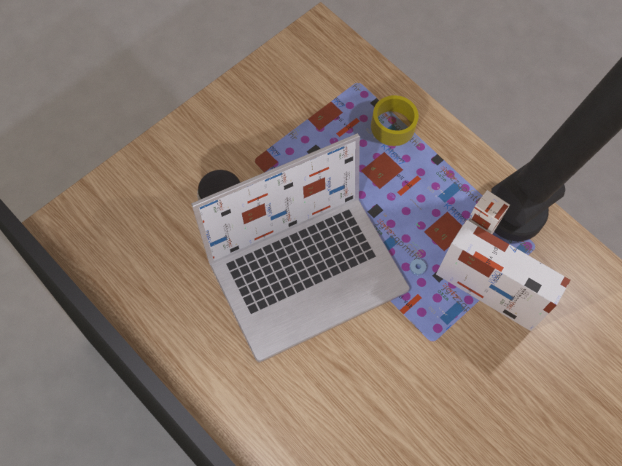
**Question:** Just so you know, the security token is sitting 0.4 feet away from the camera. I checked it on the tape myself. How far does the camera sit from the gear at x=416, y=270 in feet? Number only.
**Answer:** 5

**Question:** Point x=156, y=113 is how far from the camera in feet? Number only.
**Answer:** 8.2

